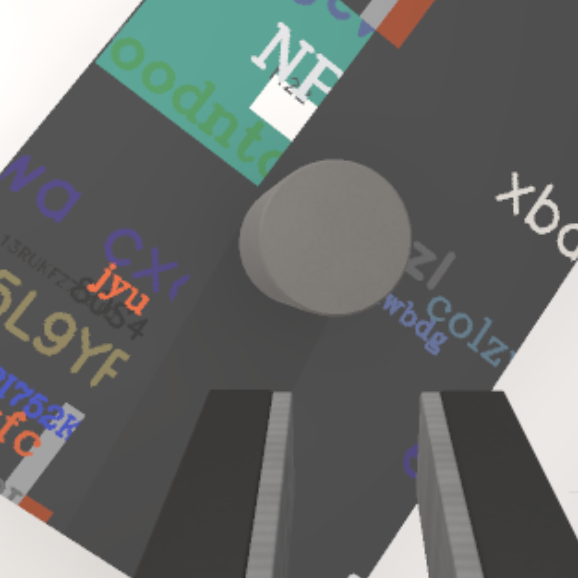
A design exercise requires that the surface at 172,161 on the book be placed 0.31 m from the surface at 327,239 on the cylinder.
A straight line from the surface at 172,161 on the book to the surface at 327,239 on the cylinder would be 0.07 m long.
